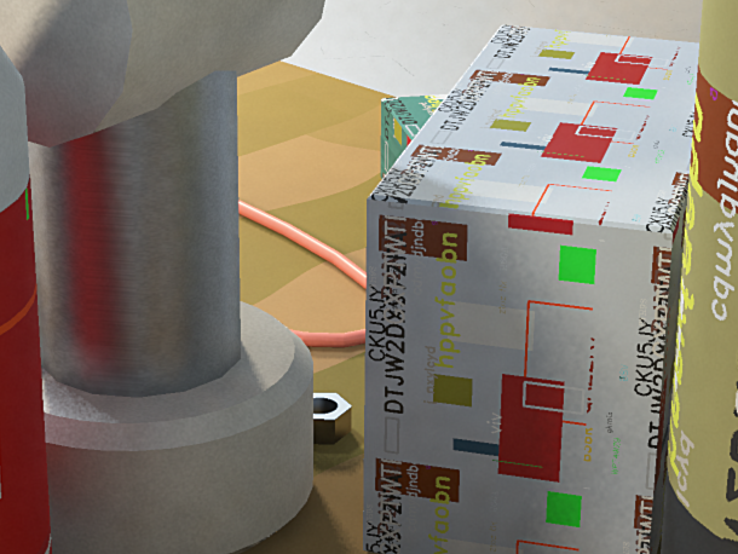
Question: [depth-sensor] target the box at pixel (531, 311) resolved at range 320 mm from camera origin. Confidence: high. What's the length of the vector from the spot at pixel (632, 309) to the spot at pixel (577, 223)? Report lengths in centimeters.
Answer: 1.7 centimeters

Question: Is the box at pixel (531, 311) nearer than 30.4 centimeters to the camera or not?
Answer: No

